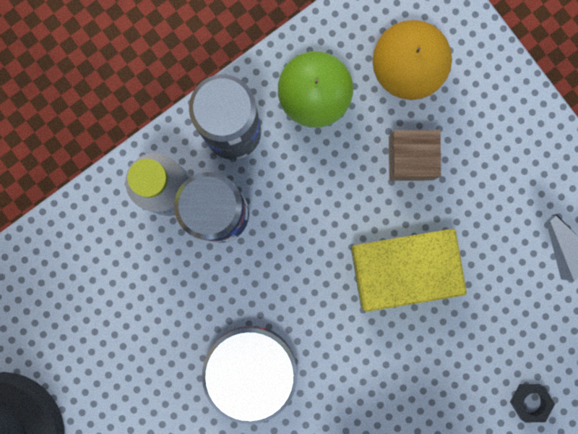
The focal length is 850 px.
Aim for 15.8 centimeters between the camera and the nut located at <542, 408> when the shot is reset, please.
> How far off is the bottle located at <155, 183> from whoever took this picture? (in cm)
67
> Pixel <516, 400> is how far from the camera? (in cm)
77.3
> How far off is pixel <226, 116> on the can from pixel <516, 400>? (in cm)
36.9
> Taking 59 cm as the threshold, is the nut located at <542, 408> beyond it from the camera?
Yes.
